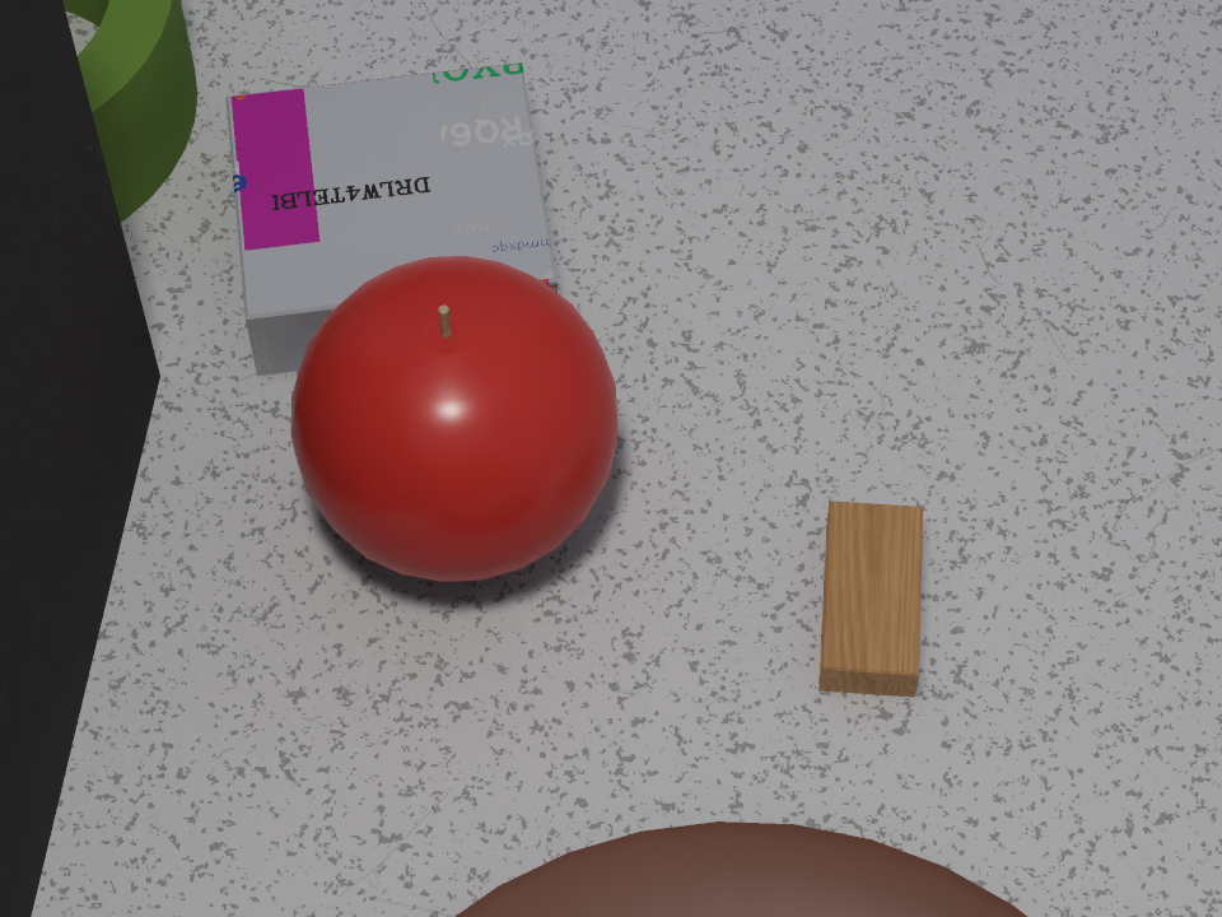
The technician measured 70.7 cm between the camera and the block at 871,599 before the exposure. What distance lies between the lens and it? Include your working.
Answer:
Depth ≈ 70.7 cm, as given
There's nothing to calculate: the depth is 70.7 cm.
